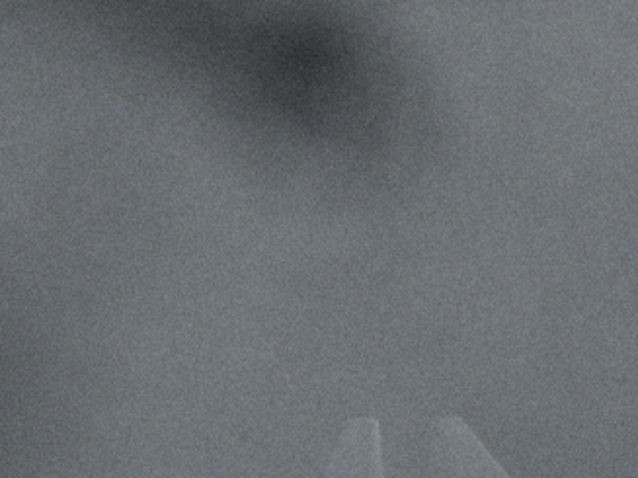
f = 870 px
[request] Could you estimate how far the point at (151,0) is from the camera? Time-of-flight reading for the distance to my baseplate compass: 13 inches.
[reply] About 7.9 inches
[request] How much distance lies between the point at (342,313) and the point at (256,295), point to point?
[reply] About 0.9 inches
